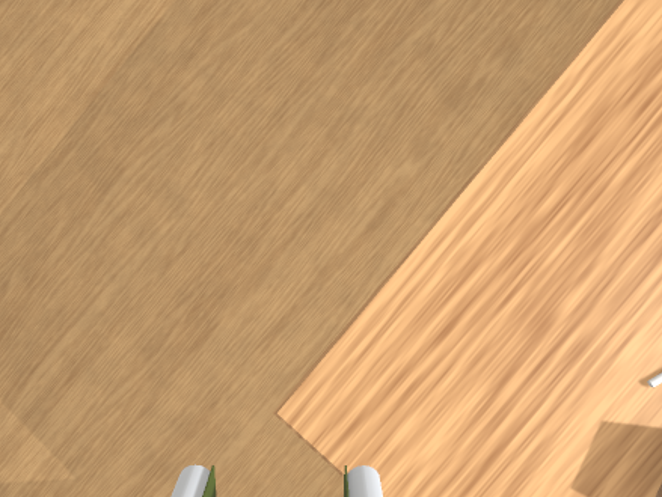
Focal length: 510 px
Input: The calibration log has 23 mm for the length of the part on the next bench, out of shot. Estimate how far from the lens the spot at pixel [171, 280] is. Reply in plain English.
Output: Roughly 1051 mm.
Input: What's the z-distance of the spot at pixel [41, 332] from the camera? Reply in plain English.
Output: I'd say 1065 mm.
